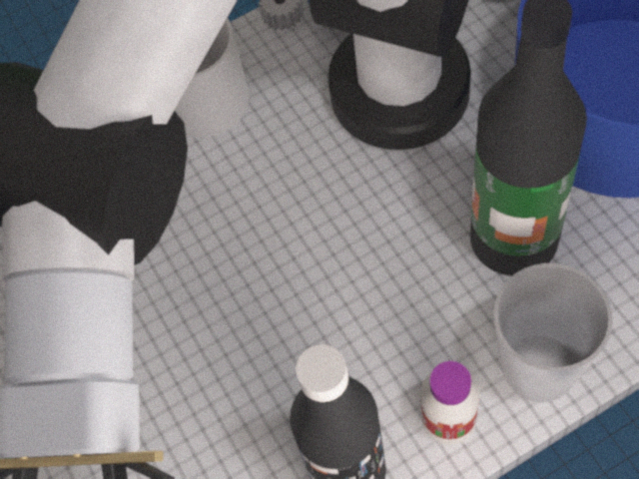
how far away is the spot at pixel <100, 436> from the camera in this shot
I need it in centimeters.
58 centimeters
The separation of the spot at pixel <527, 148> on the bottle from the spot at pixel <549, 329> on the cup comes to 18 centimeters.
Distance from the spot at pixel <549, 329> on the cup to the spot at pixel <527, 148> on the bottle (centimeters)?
18 centimeters
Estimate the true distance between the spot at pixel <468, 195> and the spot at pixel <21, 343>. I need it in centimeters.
43.9 centimeters
